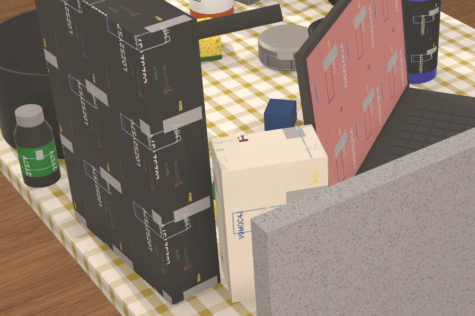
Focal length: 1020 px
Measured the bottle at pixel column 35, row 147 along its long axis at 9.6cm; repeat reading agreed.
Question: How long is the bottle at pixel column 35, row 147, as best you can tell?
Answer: 9.6cm, going by the figure you gave.

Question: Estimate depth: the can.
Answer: Depth: 138.5cm.

